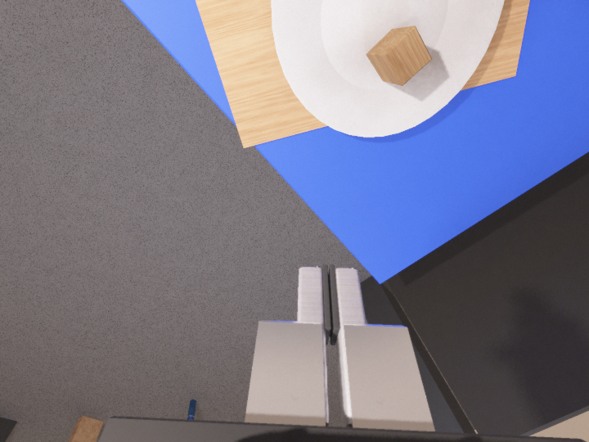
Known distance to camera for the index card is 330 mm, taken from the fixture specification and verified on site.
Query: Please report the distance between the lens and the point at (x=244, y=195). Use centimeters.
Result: The camera is separated from the point at (x=244, y=195) by 137.3 centimetres.
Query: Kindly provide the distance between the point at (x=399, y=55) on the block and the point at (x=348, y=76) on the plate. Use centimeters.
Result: The direct distance between the point at (x=399, y=55) on the block and the point at (x=348, y=76) on the plate works out to 6.1 centimetres.
